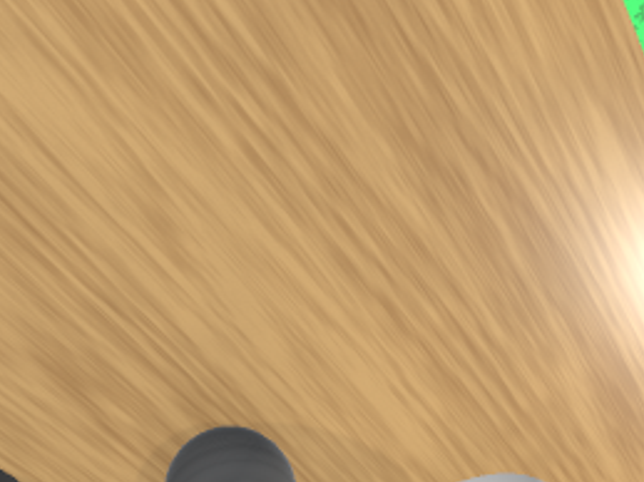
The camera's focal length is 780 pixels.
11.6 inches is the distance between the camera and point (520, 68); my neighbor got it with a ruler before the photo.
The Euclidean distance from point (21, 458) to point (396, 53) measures 8.7 inches.
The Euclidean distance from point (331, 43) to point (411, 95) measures 1.4 inches.
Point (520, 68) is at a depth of 11.6 inches.
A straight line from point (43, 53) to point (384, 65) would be 4.5 inches long.
